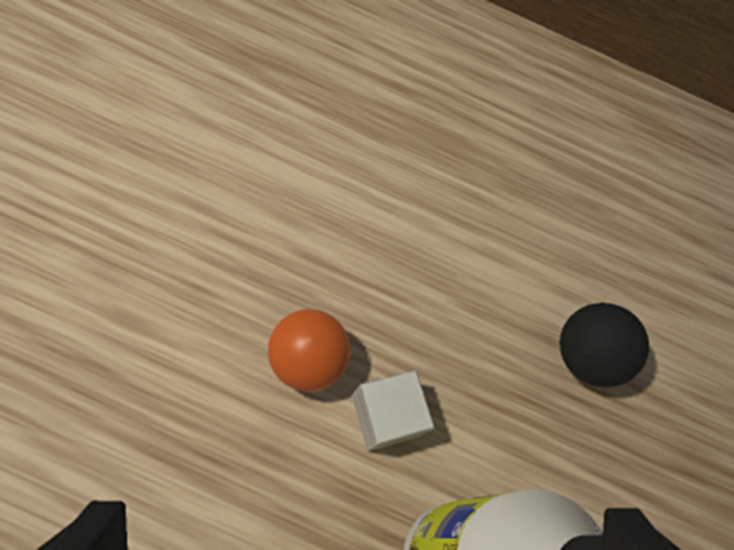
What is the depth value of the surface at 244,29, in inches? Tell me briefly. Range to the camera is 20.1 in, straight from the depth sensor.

Based on your figure, 20.1 in.

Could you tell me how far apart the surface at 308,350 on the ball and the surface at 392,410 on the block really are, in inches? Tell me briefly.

I get 2.4 in.

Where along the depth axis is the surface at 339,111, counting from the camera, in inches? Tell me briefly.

The depth is 19.6 in.

